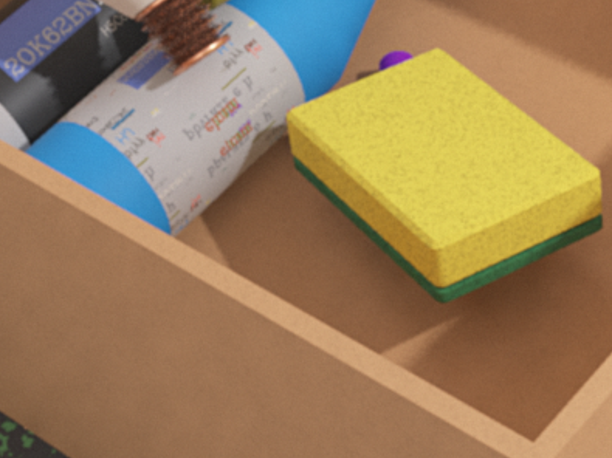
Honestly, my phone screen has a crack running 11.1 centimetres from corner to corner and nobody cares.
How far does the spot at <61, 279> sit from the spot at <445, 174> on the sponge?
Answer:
about 15.7 centimetres
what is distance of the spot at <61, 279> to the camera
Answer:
about 62.1 centimetres
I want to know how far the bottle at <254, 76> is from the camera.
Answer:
about 77.1 centimetres
